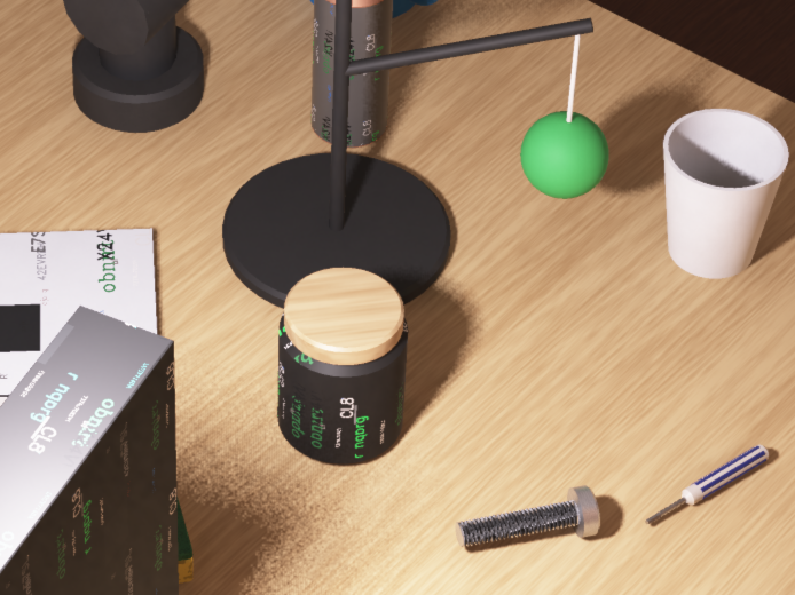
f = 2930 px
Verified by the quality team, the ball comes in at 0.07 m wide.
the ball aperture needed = 0.07 m
